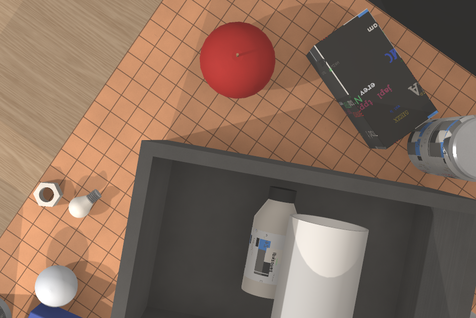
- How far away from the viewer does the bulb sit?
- The camera depth at the bulb is 65.9 cm.
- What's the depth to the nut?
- The distance from the camera to the nut is 67 cm.
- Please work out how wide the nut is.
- The physical width of the nut comes out to 3.2 cm.
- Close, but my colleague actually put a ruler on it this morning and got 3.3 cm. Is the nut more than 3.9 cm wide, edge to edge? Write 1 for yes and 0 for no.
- 0
